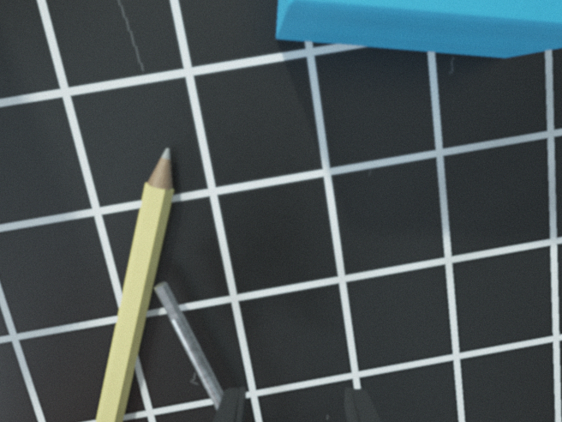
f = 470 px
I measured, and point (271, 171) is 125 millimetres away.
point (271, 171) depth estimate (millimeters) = 125
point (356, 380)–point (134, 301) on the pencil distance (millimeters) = 69
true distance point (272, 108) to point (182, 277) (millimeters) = 52
